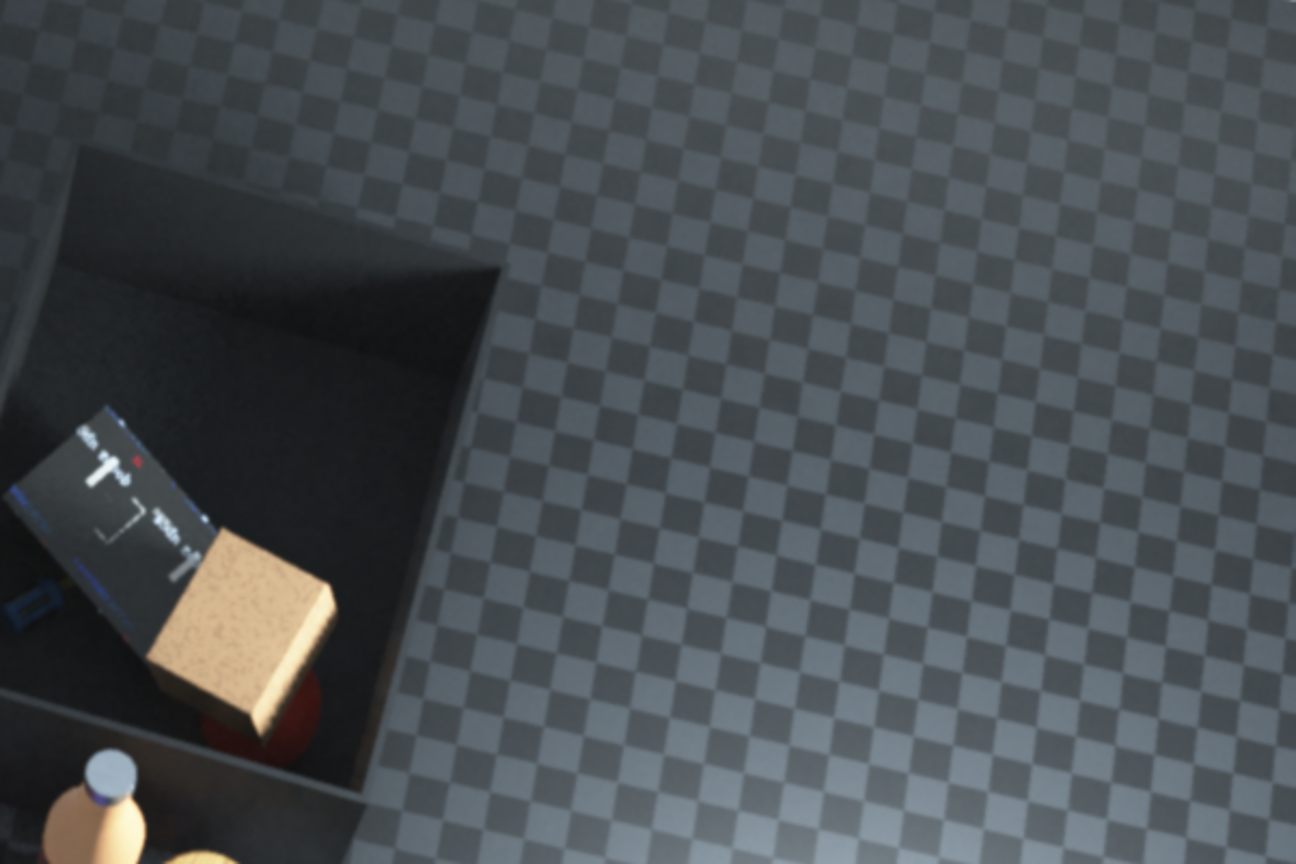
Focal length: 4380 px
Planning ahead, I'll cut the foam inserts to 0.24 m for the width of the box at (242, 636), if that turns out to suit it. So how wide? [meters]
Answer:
Approximately 0.1 meters
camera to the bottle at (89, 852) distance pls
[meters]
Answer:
Approximately 2.68 meters
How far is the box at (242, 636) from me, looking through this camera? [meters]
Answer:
Approximately 2.74 meters
